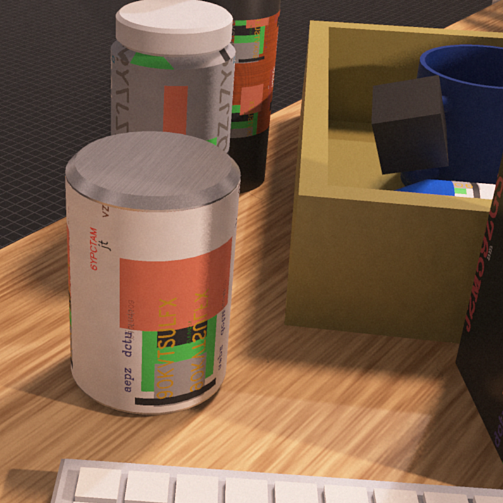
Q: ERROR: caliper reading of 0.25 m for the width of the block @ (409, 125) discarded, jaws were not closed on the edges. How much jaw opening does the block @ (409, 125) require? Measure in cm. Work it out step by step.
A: Distance: about 51.9 cm
Opposite edges: (373, 130), (445, 120)
Size in the image = sqrt((445 - 373)^2 + (130 - 120)^2) = 73 px
Focal length: about 950 px
Physical size = distance * size in the image / focal length = 51.9 * 73 / 950 = 4.0 cm
